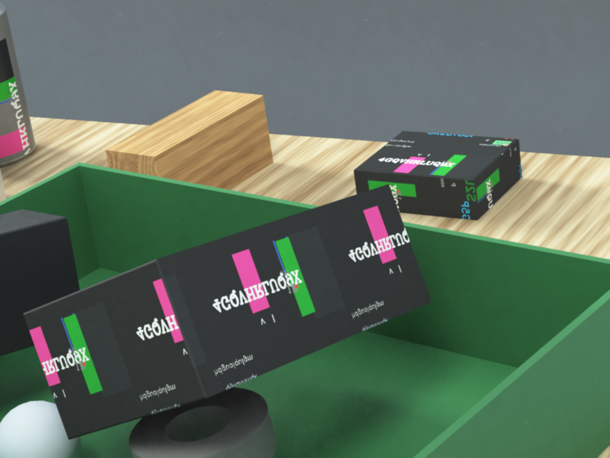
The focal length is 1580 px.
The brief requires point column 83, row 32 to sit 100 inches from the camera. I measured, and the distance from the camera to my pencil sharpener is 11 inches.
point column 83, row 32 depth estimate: 61 inches
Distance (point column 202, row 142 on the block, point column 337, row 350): 11 inches
